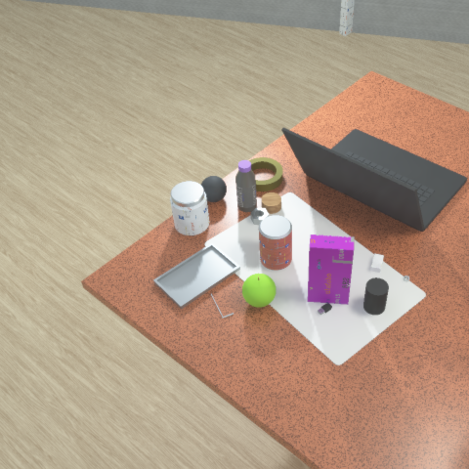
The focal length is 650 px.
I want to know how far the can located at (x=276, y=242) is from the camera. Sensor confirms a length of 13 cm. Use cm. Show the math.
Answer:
Actual span: about 13.0 cm (your figure)
Edges: (275, 215), (275, 270)
Span in pixels = 270 - 215 = 55 px
Depth = focal length * actual span / span in pixels = 650 * 13.0 / 55 = 153.6 cm
